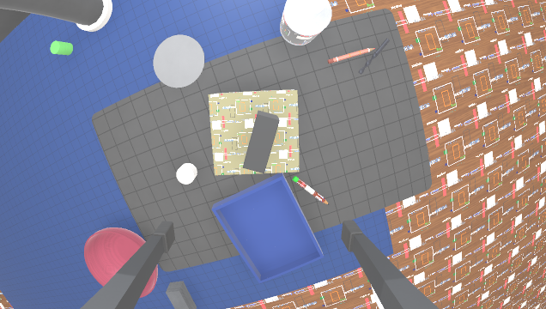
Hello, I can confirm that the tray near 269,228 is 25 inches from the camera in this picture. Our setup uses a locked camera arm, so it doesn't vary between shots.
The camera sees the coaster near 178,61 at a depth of 21.3 inches.
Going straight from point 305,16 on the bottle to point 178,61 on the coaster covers 11.3 inches.
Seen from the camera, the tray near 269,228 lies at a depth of 25 inches.
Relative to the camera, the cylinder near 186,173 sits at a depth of 22.4 inches.
